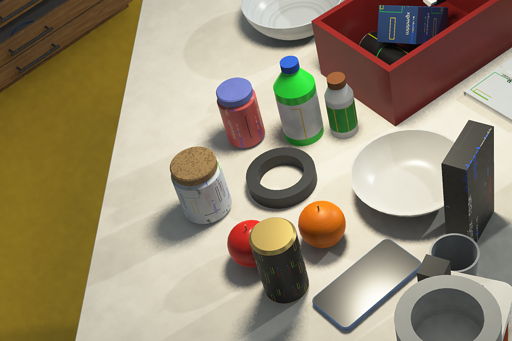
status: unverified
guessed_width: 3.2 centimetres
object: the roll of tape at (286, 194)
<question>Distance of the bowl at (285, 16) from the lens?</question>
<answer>173.1 centimetres</answer>
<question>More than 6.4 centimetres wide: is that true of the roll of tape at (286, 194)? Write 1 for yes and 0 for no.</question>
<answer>1</answer>
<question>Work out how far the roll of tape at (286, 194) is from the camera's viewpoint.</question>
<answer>137.9 centimetres</answer>
